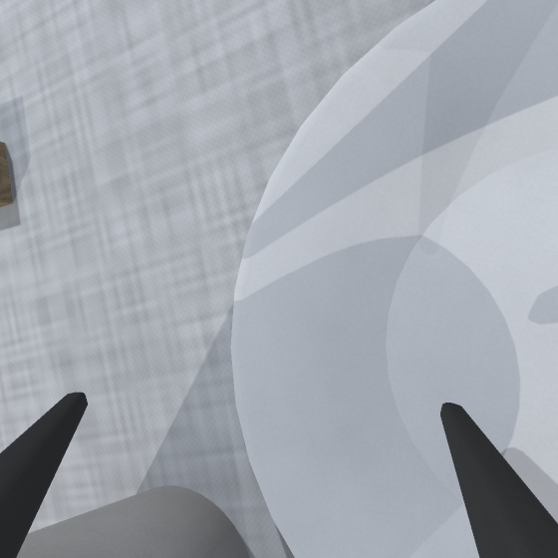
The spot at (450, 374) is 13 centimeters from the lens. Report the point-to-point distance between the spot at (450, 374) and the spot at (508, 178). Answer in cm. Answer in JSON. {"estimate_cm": 5.3}
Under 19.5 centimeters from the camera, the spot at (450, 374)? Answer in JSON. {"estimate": true}
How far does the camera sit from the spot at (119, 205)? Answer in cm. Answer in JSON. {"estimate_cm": 17.8}
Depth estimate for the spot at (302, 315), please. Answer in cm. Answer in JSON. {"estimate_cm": 13.5}
